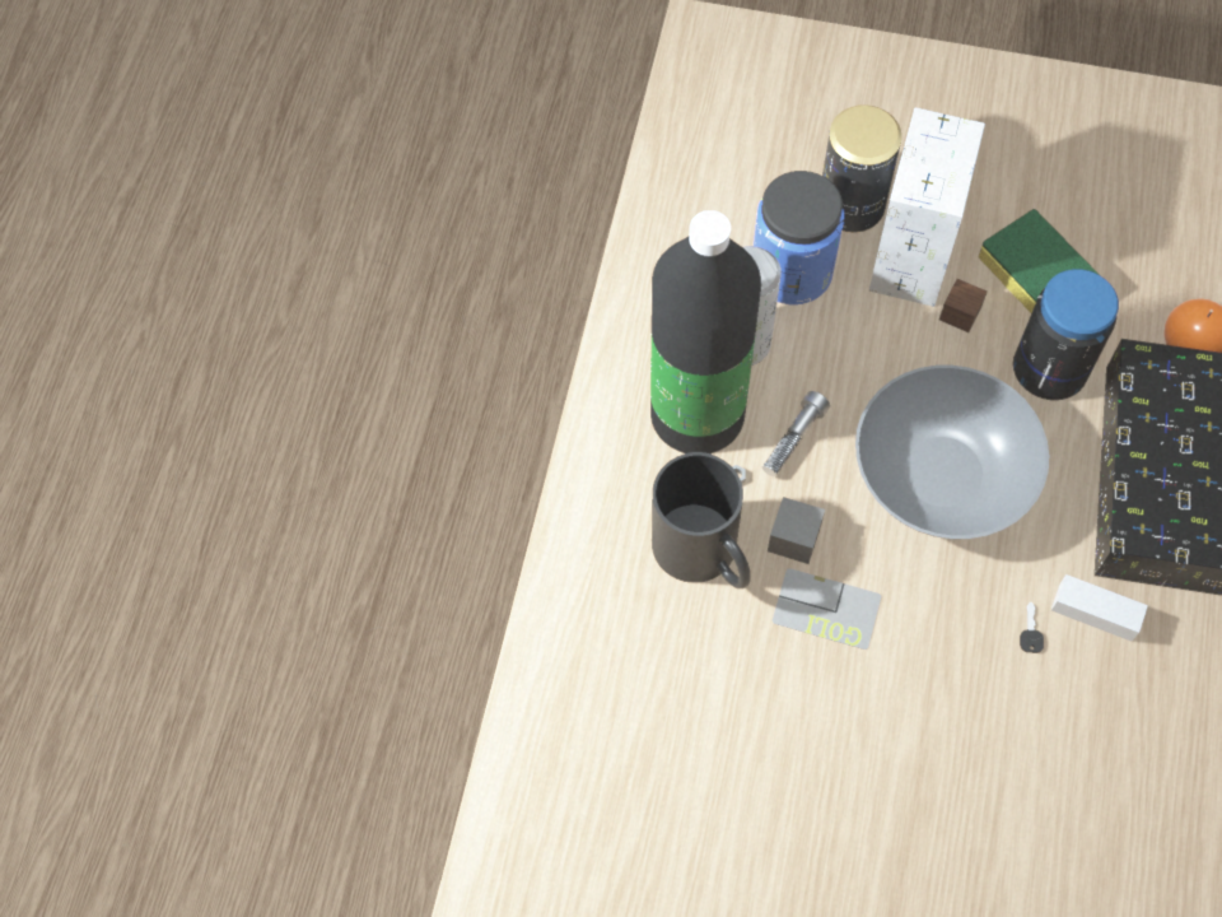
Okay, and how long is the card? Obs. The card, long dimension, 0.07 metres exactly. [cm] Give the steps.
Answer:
Real size = 7.0 cm (given)
There's nothing to calculate: the length is 7.0 cm.
